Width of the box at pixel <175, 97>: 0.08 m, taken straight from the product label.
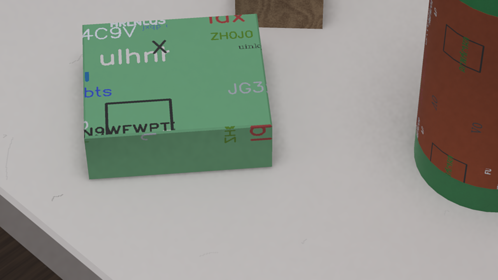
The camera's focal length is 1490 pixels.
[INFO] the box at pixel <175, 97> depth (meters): 0.65
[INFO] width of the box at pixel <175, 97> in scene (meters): 0.08
